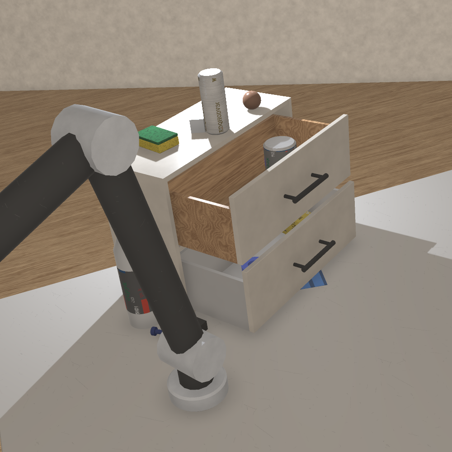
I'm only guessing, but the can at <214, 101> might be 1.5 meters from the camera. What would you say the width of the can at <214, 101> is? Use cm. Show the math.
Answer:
Depth ≈ 159.3 cm
Edges: (201, 103), (225, 100)
Size in pixels = √((225 − 201)² + (103 − 100)²) = 24 px
Focal length ≈ 750 px
Actual size = depth × size in pixels / focal length = 159.3 × 24 / 750 = 5.1 cm
